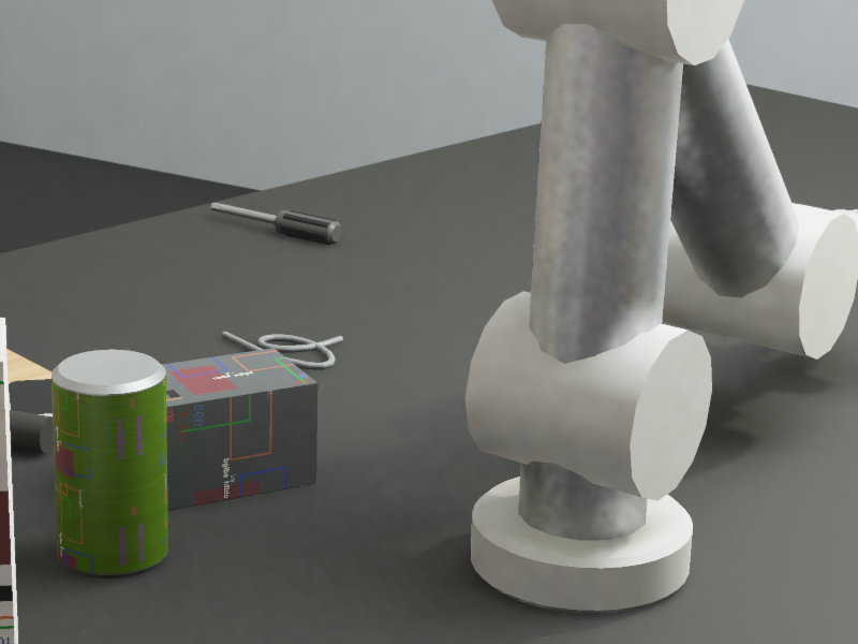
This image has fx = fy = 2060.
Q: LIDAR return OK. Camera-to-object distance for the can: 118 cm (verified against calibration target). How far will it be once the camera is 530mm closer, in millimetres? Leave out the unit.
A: 650
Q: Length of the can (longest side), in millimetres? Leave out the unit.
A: 133
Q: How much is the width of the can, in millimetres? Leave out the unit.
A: 64
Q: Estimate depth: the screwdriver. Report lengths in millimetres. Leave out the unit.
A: 1839
